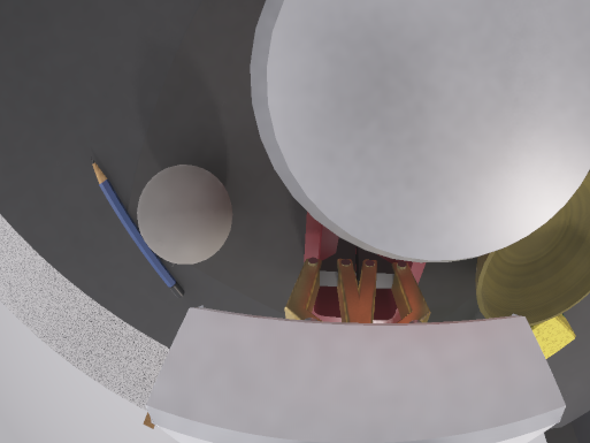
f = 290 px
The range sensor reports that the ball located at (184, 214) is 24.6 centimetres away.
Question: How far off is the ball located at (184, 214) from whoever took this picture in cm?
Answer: 24.6

